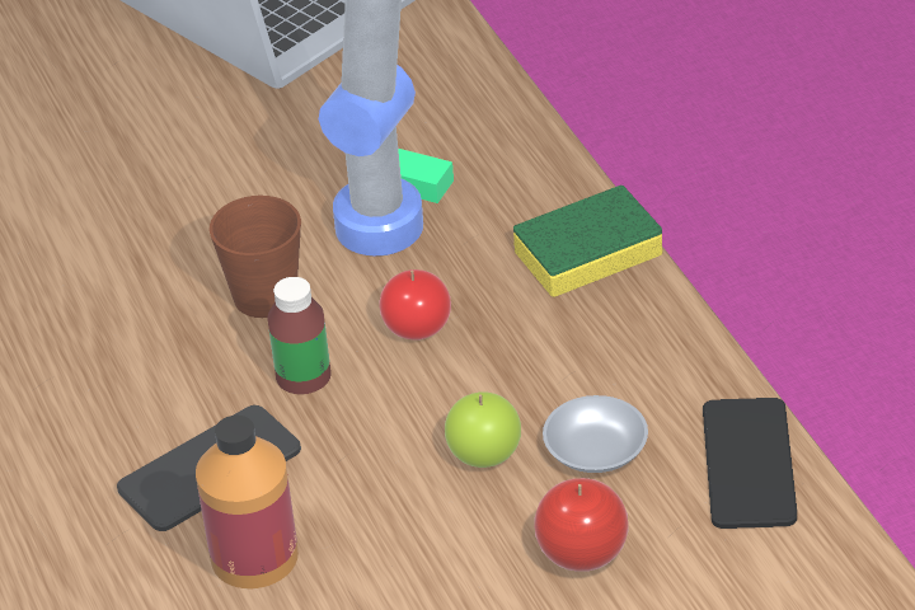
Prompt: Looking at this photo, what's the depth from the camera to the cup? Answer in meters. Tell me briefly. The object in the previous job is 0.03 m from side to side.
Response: Approximately 2.44 m.

